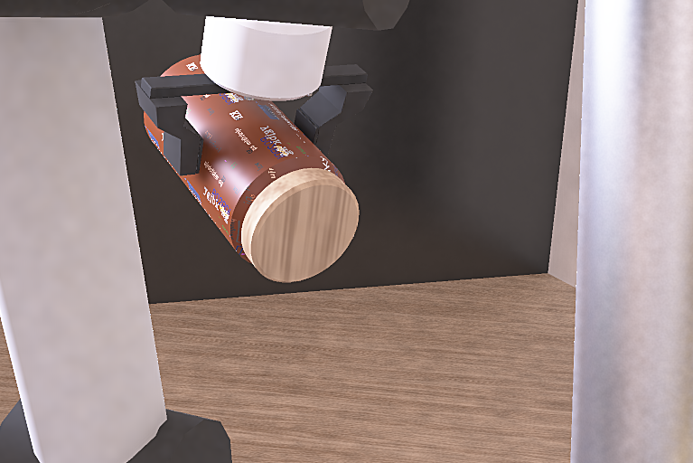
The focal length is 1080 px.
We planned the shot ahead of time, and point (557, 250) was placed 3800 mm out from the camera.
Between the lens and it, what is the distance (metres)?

Point (557, 250) has a depth from the camera of 3.8 metres.

